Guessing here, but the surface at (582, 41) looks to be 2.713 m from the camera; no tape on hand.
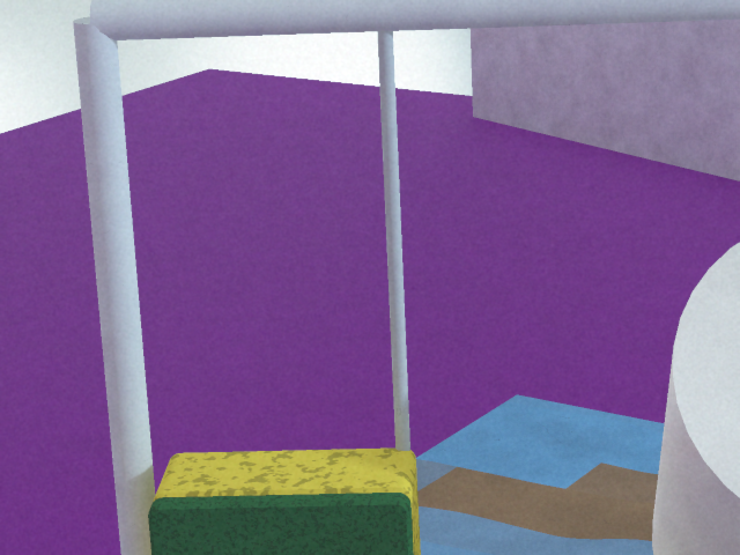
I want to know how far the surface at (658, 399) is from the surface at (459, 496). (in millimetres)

About 2642 mm

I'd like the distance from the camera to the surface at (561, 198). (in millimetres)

About 4972 mm

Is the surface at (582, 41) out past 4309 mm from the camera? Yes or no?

Yes

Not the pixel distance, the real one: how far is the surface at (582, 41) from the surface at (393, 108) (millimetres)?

About 4976 mm

